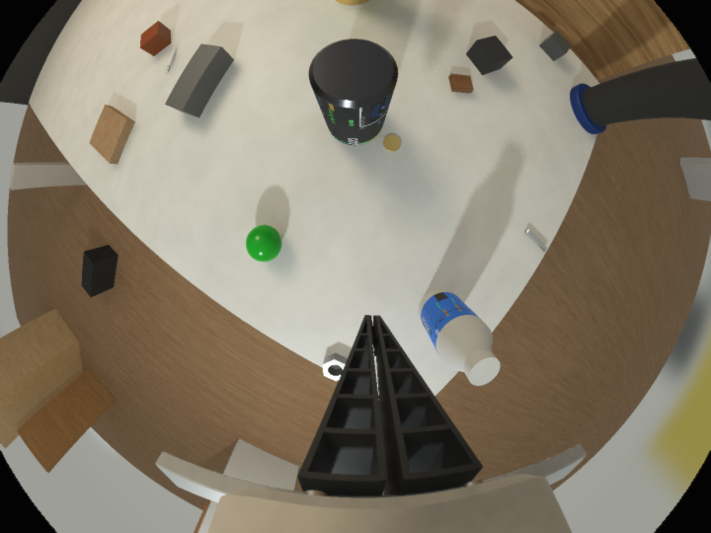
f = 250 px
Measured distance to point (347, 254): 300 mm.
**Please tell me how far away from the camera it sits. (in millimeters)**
300 mm

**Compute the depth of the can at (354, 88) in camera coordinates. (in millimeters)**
Roughly 145 mm

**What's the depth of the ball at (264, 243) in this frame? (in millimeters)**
Roughly 256 mm

